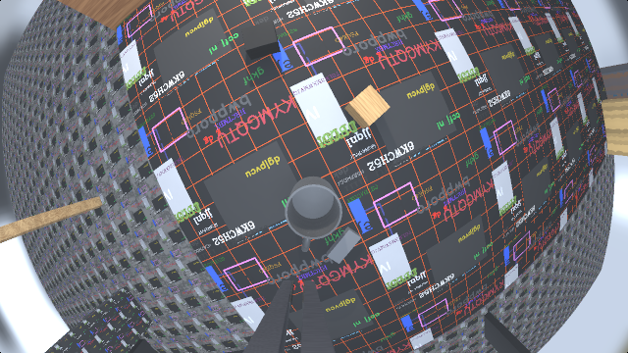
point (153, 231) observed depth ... 1.111 meters
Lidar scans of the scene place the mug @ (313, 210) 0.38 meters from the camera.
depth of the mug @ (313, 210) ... 0.38 meters
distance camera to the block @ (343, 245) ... 0.377 meters
